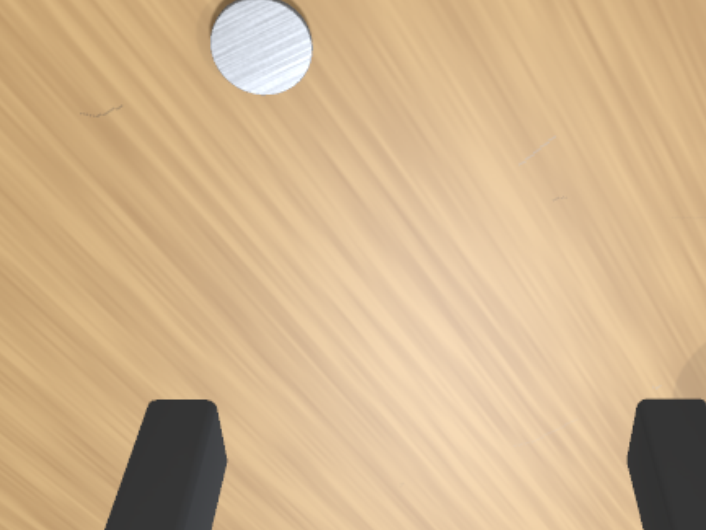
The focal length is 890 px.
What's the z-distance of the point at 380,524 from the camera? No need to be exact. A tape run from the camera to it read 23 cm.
The answer is 23 cm.
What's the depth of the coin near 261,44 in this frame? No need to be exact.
The depth is 16 cm.
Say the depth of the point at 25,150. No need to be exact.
The depth is 17 cm.
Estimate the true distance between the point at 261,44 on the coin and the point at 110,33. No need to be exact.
3 cm
